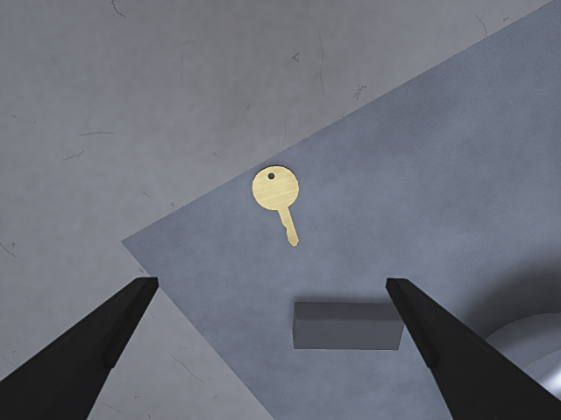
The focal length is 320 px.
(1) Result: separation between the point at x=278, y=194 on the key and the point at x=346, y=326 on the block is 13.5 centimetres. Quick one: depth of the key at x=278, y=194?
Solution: 25.4 centimetres
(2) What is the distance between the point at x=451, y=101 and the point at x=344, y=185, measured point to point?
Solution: 9.9 centimetres
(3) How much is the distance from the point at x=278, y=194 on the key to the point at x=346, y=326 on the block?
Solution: 13.5 centimetres
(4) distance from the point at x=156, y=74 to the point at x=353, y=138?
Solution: 15 centimetres
